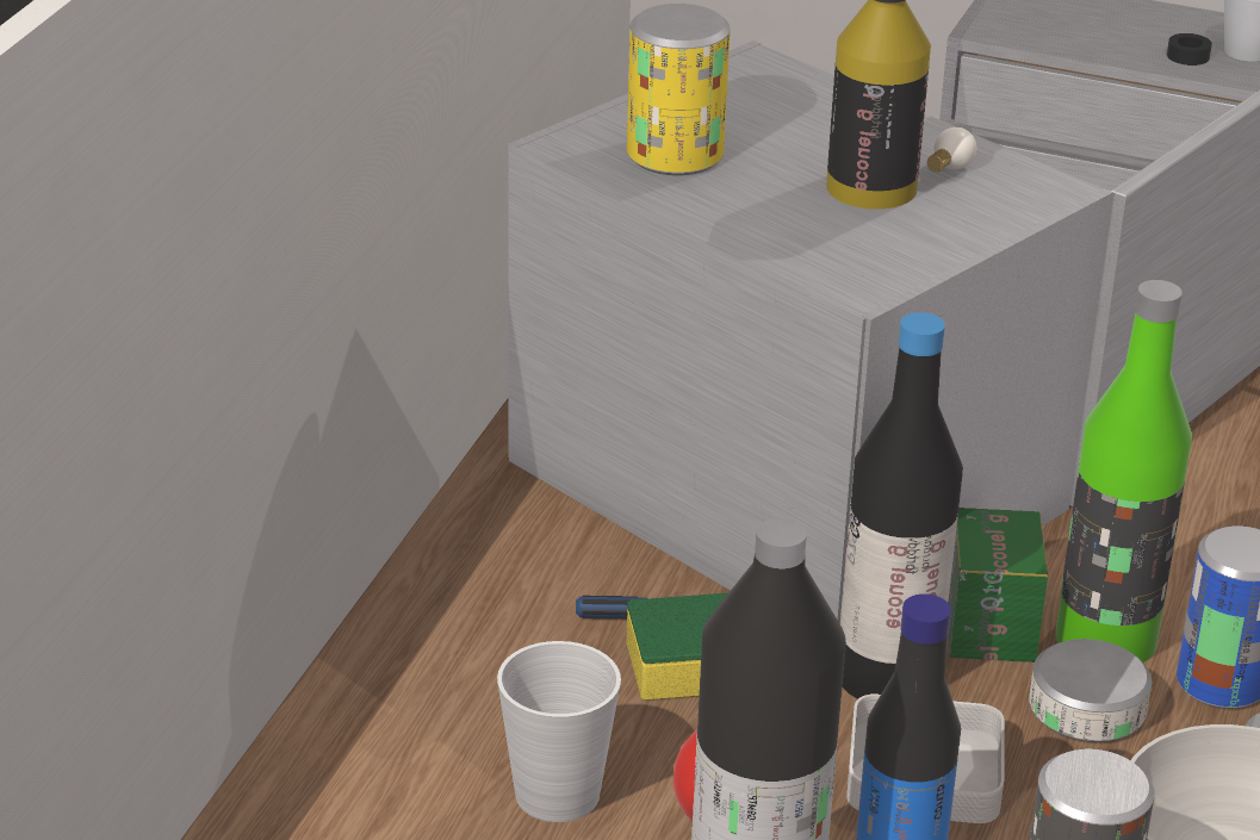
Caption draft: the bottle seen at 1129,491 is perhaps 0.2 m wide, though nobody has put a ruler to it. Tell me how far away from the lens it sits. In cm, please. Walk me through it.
Real span ≈ 7.4 cm
Opposite edges: (1080, 459), (1185, 476)
Span in pixels = sqrt((1185 - 1080)^2 + (476 - 459)^2) = 106 px
Focal length ≈ 2750 px
Distance from the camera = focal length * real span / span in pixels = 2750 * 7.4 / 106 = 192.0 cm
